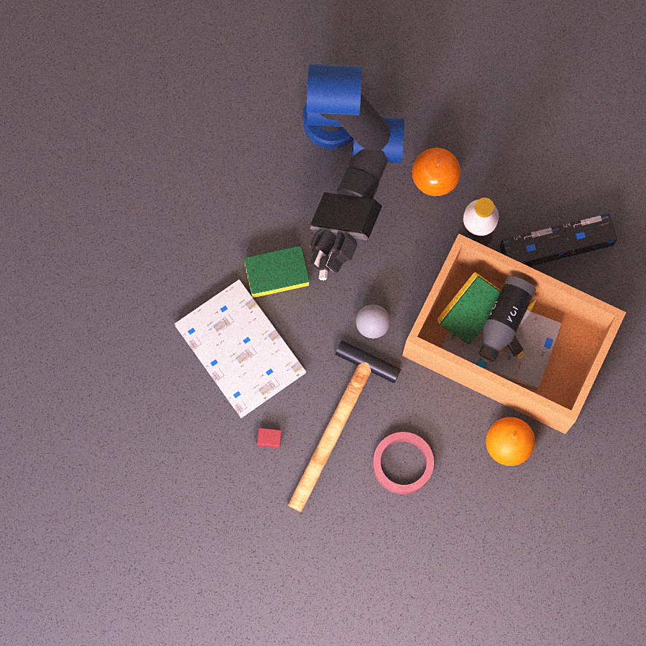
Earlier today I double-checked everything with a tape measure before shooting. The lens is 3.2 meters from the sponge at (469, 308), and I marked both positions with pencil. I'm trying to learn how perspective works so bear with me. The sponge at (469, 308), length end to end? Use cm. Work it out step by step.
Distance from the camera: about 320.0 cm, as given
Edge pixels: (452, 332), (491, 283)
Size in pixels = sqrt((491 - 452)^2 + (332 - 283)^2) = 63 px
Focal length: about 1960 px
Real size = distance from the camera * size in pixels / focal length = 320.0 * 63 / 1960 = 10.3 cm
